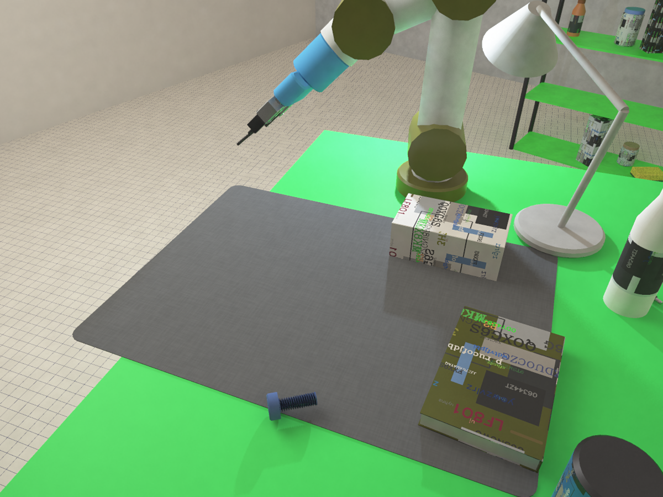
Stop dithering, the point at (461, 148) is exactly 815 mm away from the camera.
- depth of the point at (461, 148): 815 mm
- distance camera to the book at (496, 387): 548 mm
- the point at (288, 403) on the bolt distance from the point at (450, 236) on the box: 319 mm
